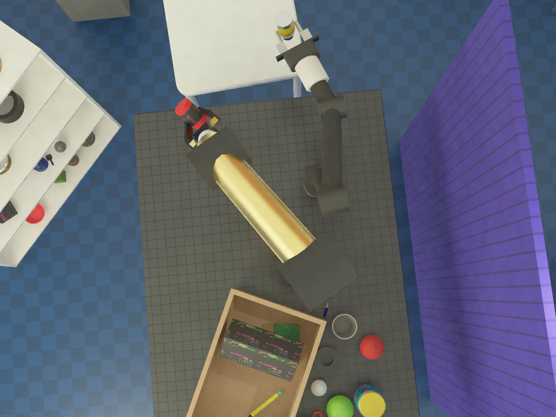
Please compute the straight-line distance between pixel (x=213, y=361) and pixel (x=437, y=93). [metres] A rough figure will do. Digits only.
1

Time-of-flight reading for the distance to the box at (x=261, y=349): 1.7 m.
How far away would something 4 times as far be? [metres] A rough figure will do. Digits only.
6.8

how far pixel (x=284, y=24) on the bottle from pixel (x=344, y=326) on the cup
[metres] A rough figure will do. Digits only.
0.8

